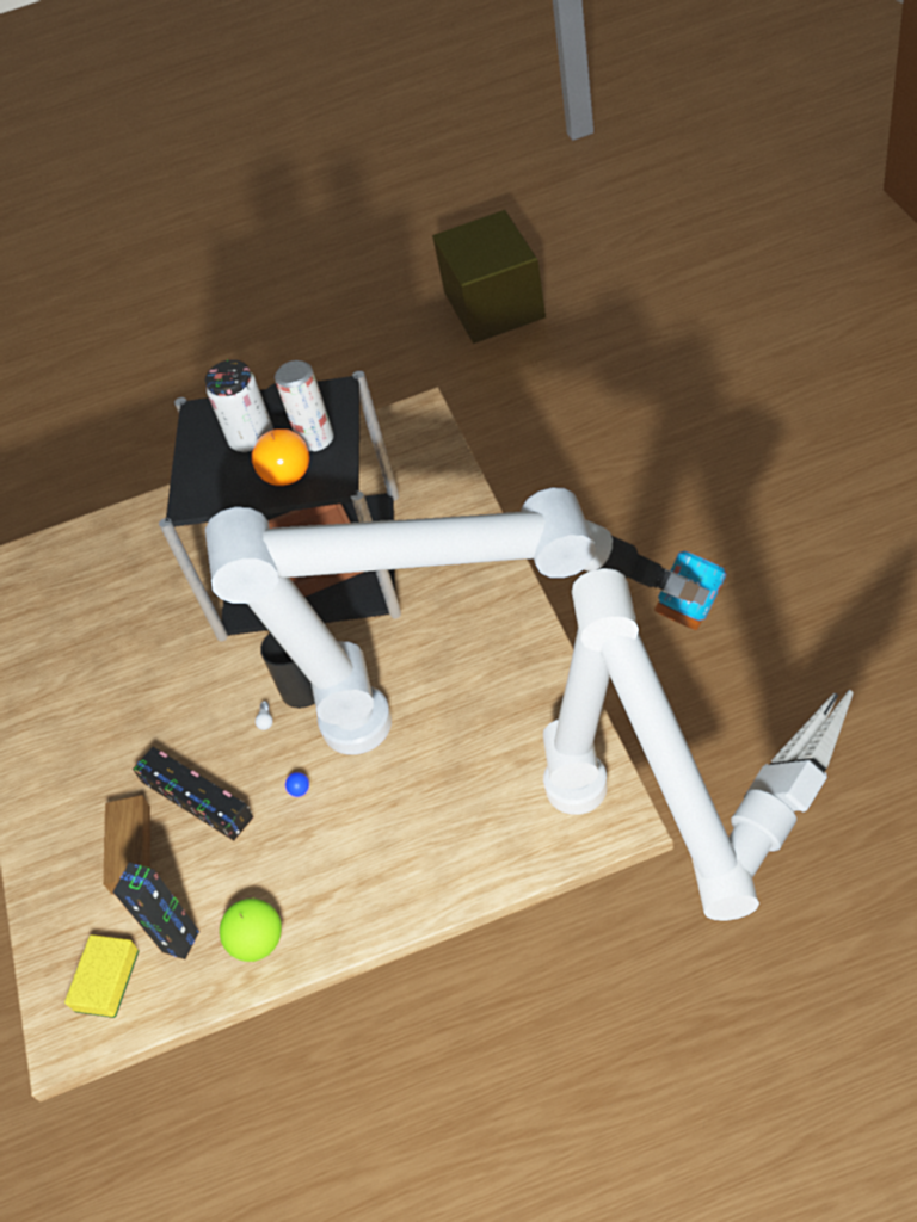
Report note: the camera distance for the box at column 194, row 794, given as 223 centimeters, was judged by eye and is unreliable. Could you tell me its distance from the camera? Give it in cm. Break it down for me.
Actual span: about 5.2 cm
Edge pixels: (183, 808), (203, 776)
Apparent span = sqrt((203 - 183)^2 + (808 - 776)^2) = 38 px
Focal length: about 1340 px
Distance from the camera = focal length * actual span / apparent span = 1340 * 5.2 / 38 = 183.4 cm
